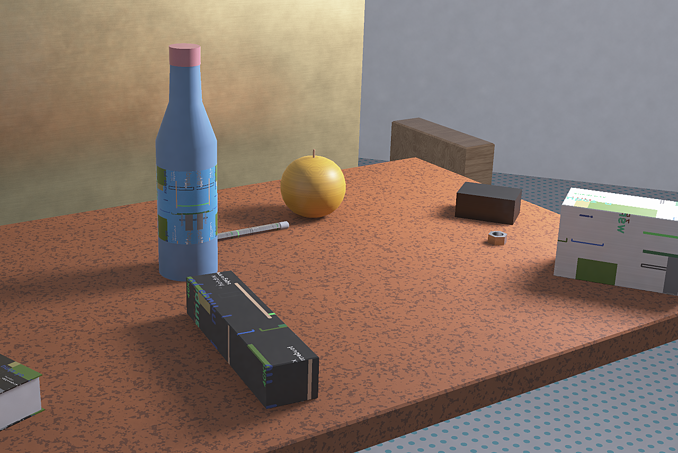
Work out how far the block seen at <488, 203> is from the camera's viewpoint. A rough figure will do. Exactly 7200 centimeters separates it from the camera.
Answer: That 7200 centimeters doesn't fit this picture. I'd estimate 122 centimeters.
